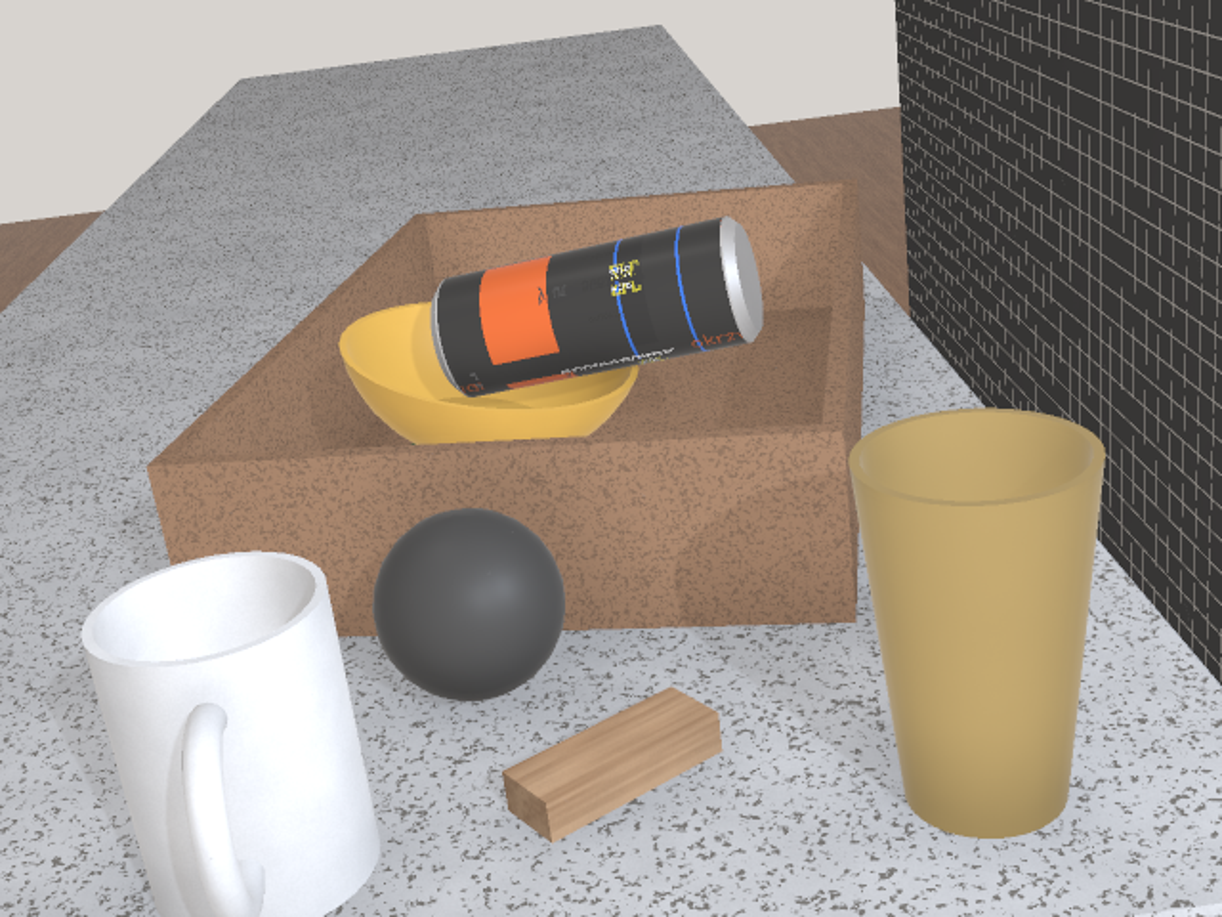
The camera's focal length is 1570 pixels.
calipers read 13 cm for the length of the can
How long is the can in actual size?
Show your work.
Real size = 13.0 cm (as stated)
No estimate is needed, so the answer is 13.0 cm.
